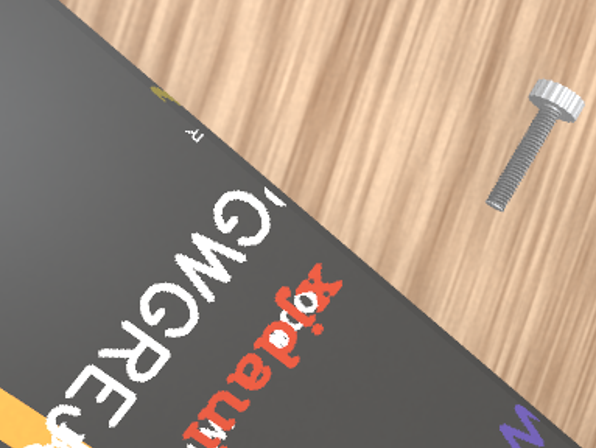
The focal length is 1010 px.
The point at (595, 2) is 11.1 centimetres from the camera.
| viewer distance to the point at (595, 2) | 11.1 centimetres |
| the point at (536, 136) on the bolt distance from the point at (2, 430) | 6.1 centimetres |
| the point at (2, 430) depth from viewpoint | 8.4 centimetres |
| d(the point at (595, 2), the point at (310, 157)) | 3.7 centimetres |
